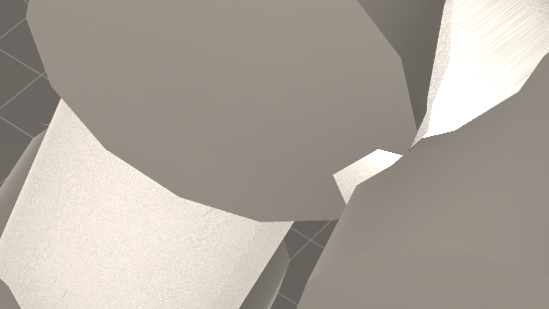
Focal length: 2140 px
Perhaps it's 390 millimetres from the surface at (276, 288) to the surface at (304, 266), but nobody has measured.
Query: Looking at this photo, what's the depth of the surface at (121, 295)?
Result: The camera is 625 millimetres from the surface at (121, 295).
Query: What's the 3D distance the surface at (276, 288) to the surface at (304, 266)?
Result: About 180 millimetres apart.
